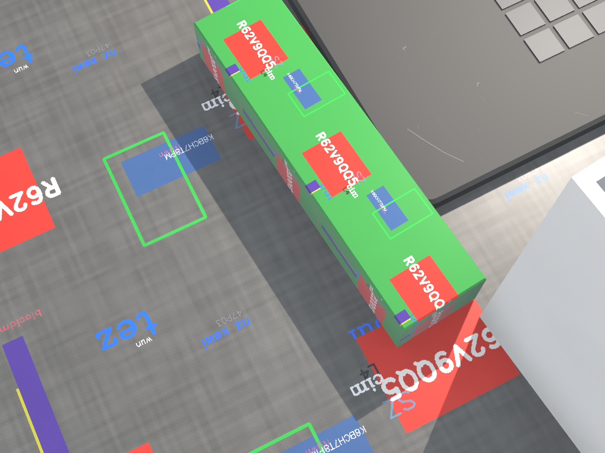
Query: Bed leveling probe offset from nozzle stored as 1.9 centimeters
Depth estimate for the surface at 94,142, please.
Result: 48.6 centimeters
